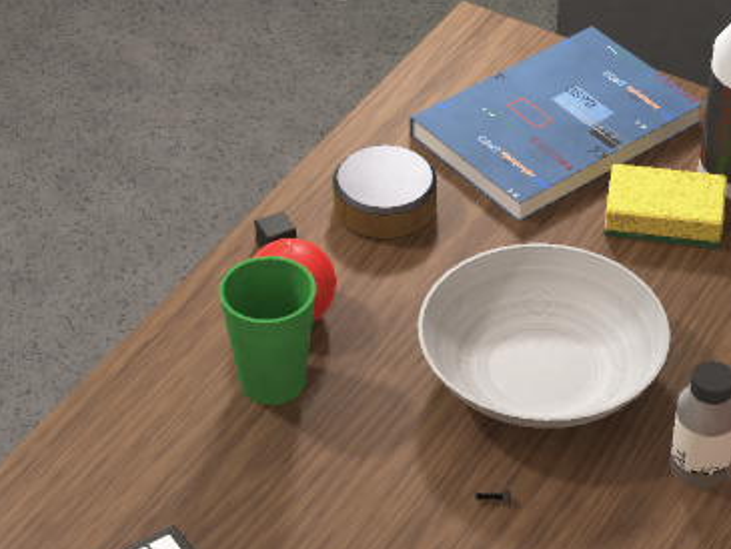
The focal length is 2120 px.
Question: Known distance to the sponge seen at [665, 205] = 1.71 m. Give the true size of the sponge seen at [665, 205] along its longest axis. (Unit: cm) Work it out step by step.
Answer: Distance from the camera ≈ 171.0 cm (your figure)
Opposite edges: (607, 199), (723, 212)
Apparent size = √((723 - 607)² + (212 - 199)²) = 117 px
Physical size = distance from the camera × apparent size / focal length = 171.0 × 117 / 2120 = 9.4 cm
